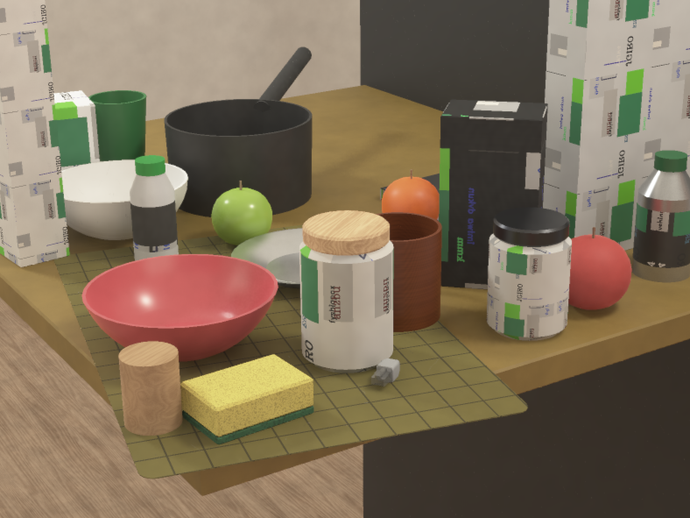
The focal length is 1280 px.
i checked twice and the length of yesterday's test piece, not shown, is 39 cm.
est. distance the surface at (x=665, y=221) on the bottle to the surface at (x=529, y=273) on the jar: 20.1 cm
